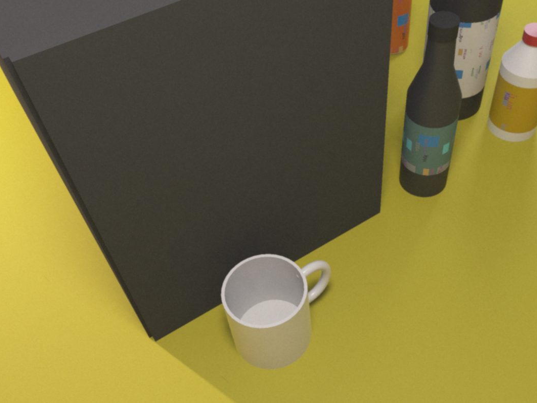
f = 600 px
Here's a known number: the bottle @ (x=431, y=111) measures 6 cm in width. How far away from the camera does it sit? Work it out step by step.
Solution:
True span: about 6.0 cm (your figure)
Opposite edges: (406, 99), (459, 108)
Apparent span = sqrt((459 - 406)^2 + (108 - 99)^2) = 54 px
Depth = focal length * true span / apparent span = 600 * 6.0 / 54 = 66.7 cm
